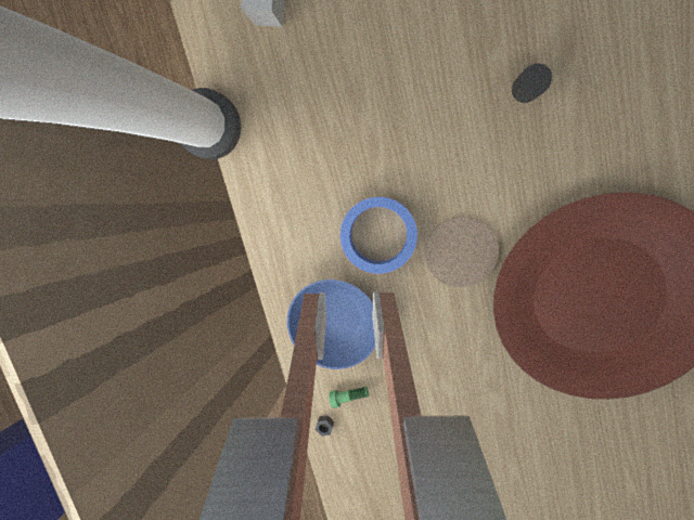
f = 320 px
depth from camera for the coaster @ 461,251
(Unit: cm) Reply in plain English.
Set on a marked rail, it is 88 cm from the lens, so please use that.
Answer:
That's given as 88 cm.
